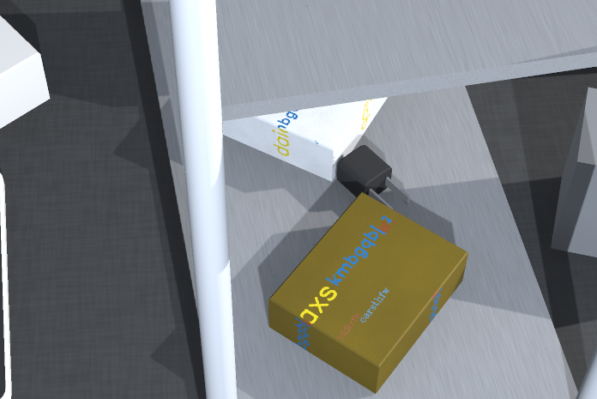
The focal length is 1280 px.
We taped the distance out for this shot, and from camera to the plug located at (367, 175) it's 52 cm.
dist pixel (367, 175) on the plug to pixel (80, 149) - 13 cm
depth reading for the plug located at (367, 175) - 52 cm
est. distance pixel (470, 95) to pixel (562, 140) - 5 cm
